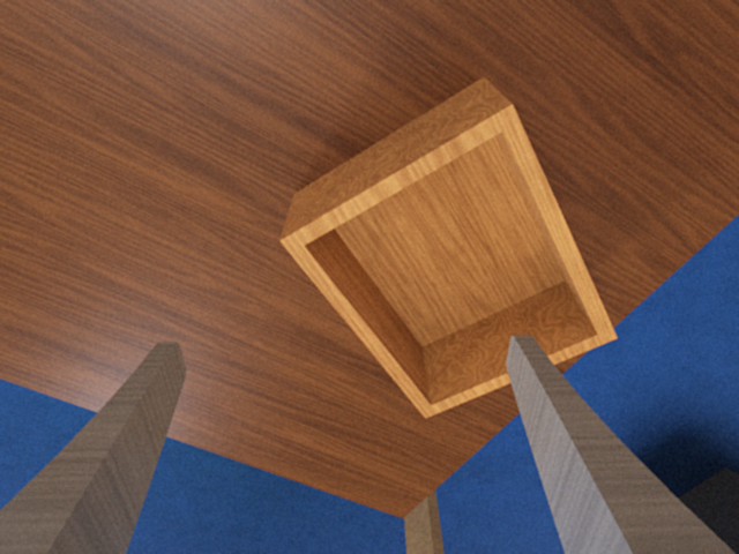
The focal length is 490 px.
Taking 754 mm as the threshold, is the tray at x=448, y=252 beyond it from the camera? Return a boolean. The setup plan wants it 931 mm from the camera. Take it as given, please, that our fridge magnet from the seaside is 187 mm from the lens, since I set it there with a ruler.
False
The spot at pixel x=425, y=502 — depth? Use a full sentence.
The distance between the lens and the spot at pixel x=425, y=502 is 1485 mm.
